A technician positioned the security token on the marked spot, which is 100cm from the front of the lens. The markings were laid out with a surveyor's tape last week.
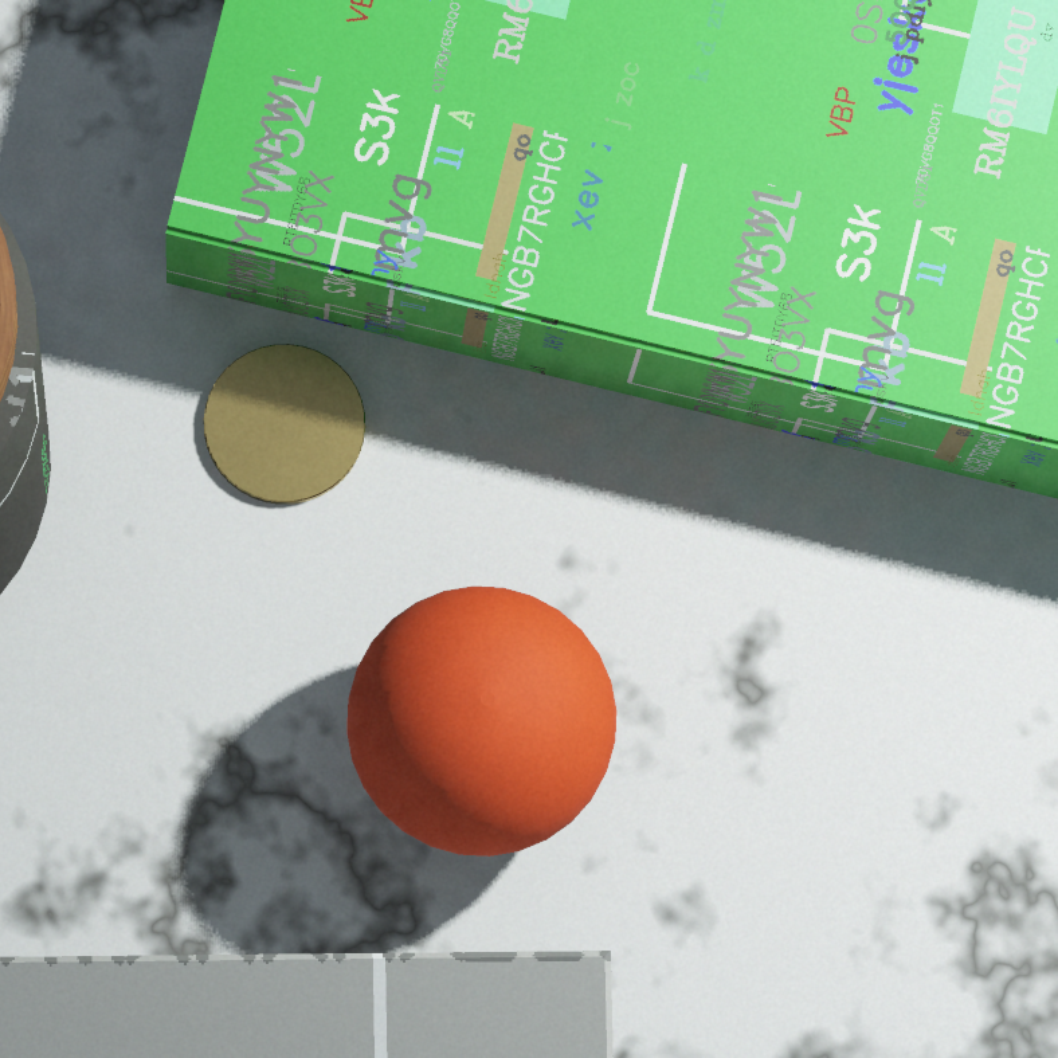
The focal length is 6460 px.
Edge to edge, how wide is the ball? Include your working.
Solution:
Distance from the camera ~ 94.6 cm
Edges: (352, 684), (610, 758)
Size in pixels = sqrt((610 - 352)**2 + (758 - 684)**2) = 268 px
Real size = distance from the camera * size in pixels / focal length = 94.6 * 268 / 6460 = 3.9 cm
